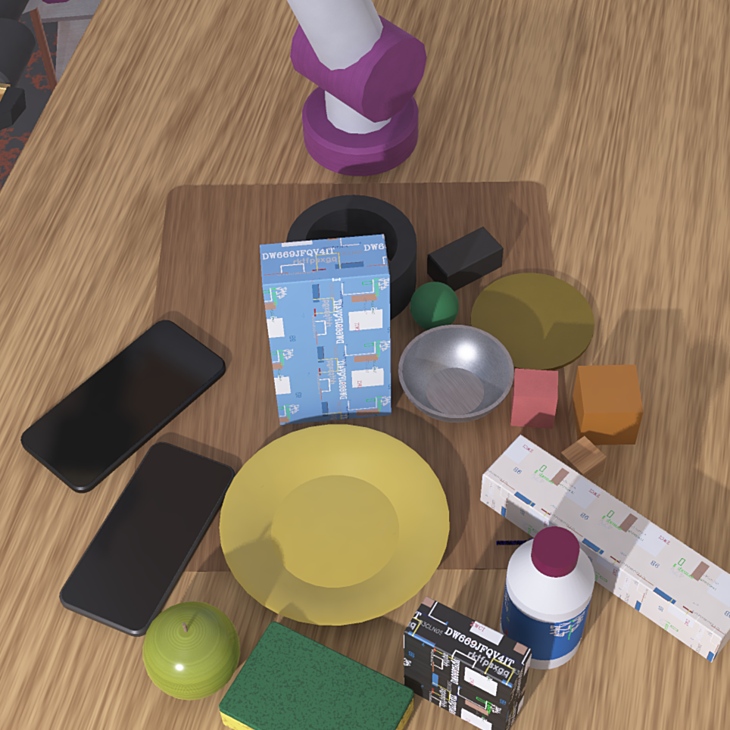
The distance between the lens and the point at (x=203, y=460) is 1.057 m.
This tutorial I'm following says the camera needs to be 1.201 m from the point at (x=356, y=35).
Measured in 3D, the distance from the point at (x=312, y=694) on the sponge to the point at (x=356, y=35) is 0.526 m.
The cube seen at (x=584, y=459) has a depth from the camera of 1.032 m.
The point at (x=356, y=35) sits 1.122 m from the camera.
